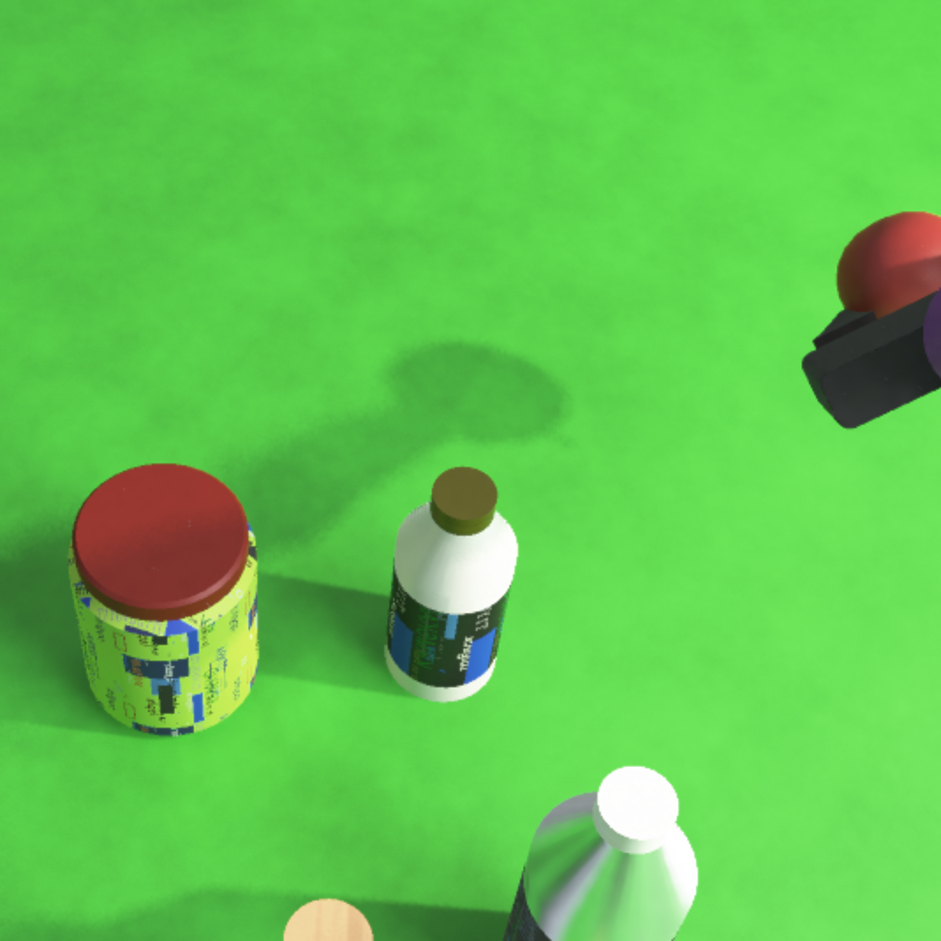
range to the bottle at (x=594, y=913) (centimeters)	67.6
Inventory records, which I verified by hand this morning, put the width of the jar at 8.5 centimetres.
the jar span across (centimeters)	8.5
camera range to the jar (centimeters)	78.9
